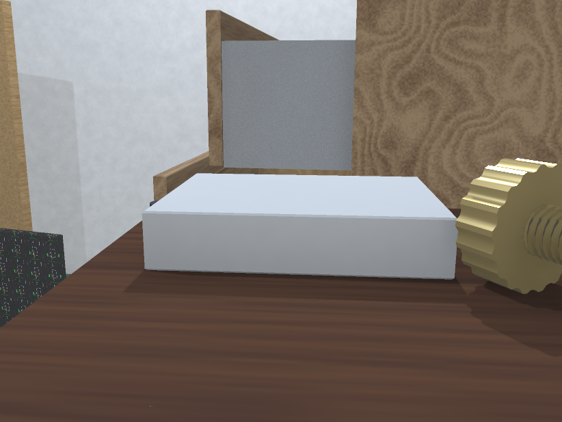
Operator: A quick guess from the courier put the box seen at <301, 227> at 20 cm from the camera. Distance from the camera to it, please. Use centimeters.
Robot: The camera is 22.9 cm from the box seen at <301, 227>.
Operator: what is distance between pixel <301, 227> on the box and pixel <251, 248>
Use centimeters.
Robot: Approximately 2.2 cm.
